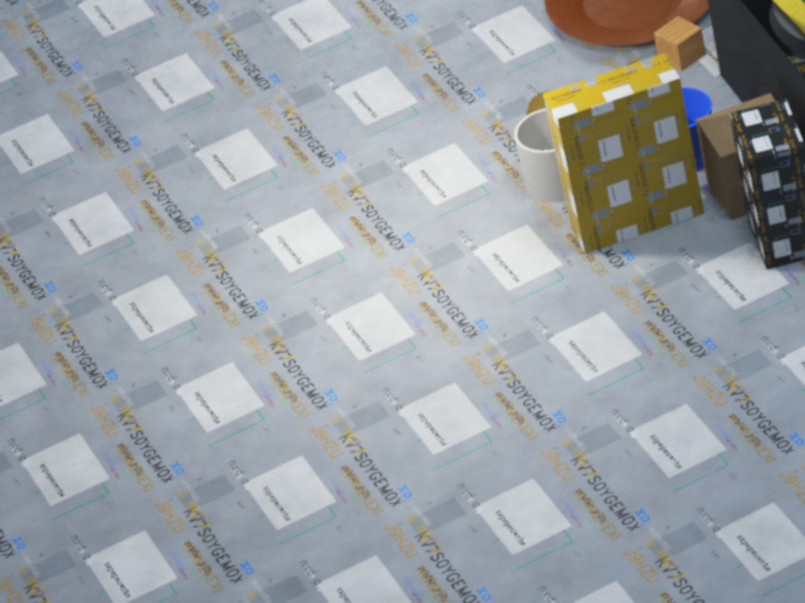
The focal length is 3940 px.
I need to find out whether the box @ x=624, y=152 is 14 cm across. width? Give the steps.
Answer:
Depth ≈ 463.3 cm
Edges: (558, 167), (691, 139)
Apparent size = √((691 − 558)² + (167 − 139)²) = 136 px
Physical size = depth × apparent size / focal length = 463.3 × 136 / 3940 = 16.0 cm
